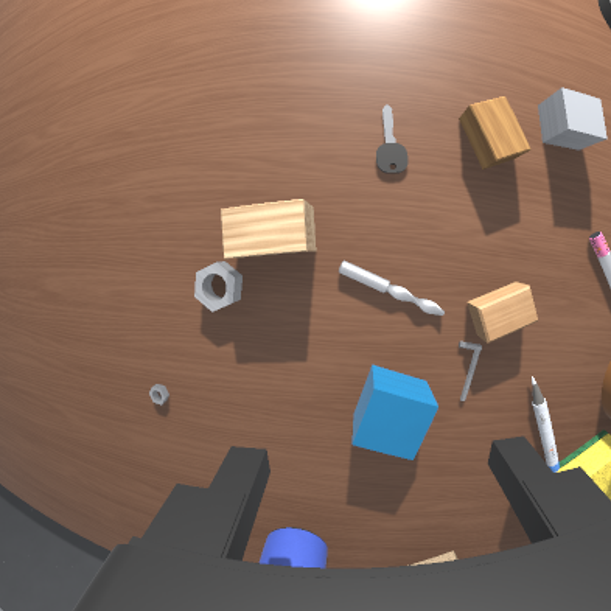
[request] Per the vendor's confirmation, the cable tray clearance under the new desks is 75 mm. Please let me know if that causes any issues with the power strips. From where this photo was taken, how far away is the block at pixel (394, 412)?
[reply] approximately 163 mm
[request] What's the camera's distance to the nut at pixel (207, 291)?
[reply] approximately 200 mm
